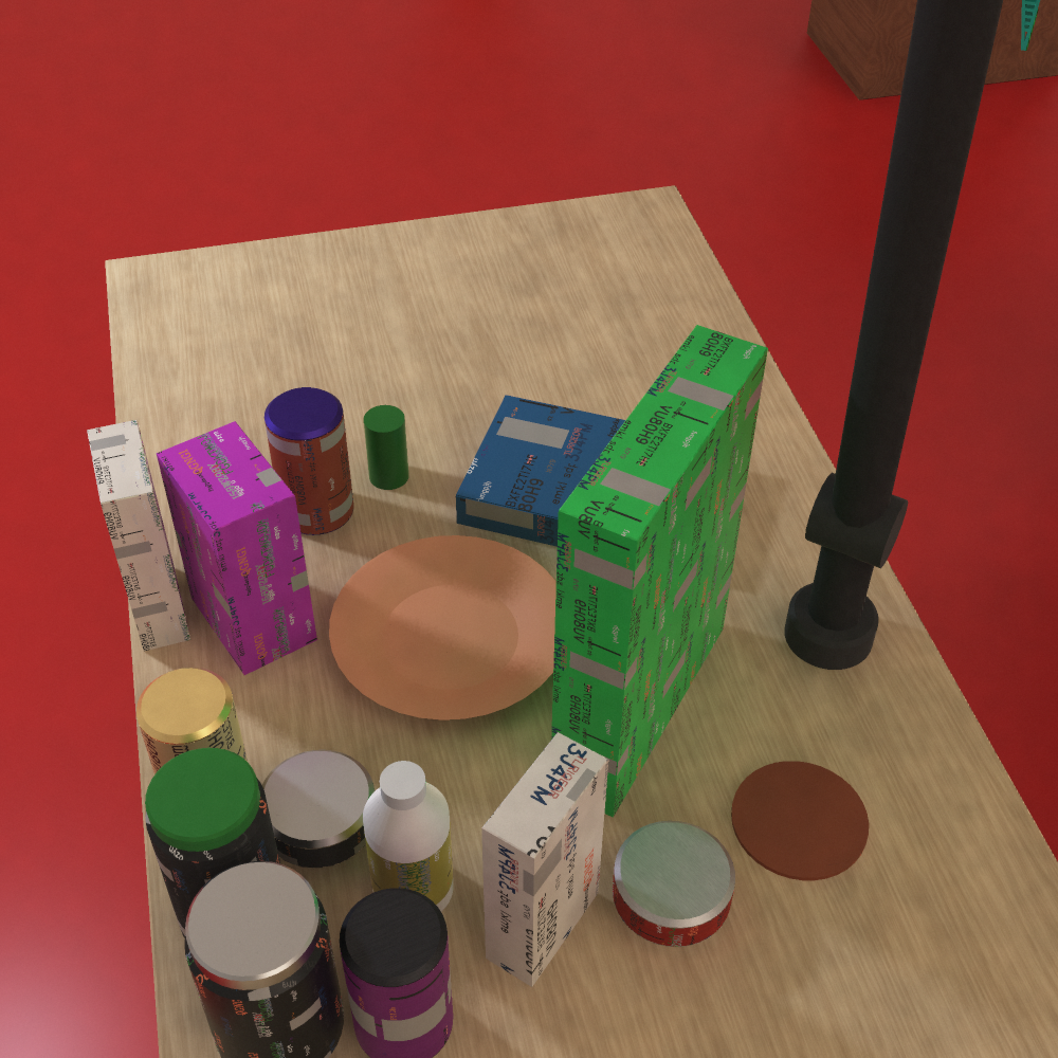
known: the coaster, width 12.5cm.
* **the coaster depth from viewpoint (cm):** 133.2
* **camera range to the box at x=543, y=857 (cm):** 109.2
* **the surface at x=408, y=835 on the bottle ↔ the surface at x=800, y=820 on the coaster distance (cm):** 38.2
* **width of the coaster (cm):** 12.5
